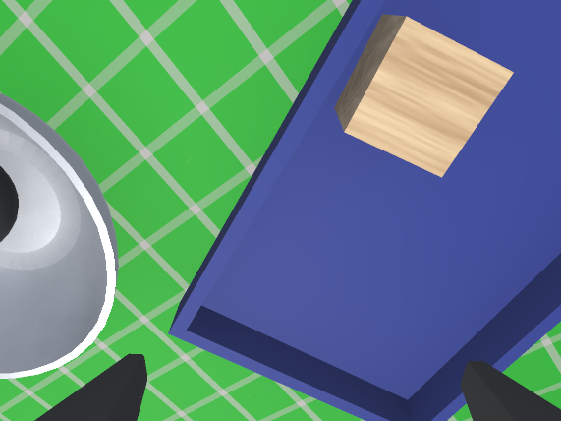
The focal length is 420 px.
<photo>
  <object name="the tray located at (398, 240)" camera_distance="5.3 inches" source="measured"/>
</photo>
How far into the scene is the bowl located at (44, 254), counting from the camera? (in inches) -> 5.5 inches
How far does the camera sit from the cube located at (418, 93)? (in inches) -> 3.6 inches
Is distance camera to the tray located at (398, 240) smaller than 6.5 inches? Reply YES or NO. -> YES
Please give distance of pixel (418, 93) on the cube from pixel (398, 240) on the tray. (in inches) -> 2.2 inches
